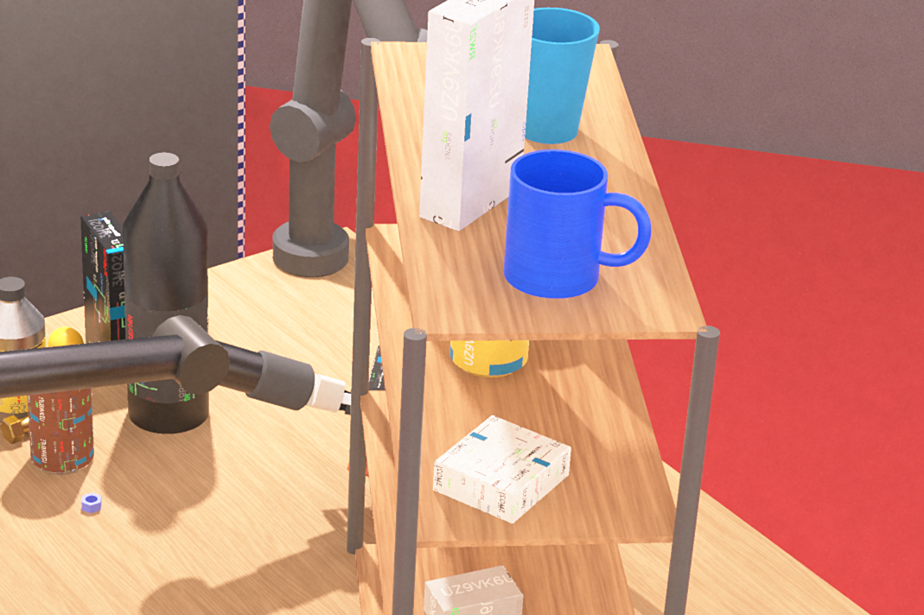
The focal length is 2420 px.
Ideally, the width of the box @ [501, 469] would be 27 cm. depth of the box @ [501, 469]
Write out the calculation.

Physical span: about 8.5 cm
Opposite edges: (452, 447), (551, 489)
Apparent span = sqrt((551 - 452)^2 + (489 - 447)^2) = 108 px
Depth = focal length * physical span / apparent span = 2420 * 8.5 / 108 = 190.5 cm
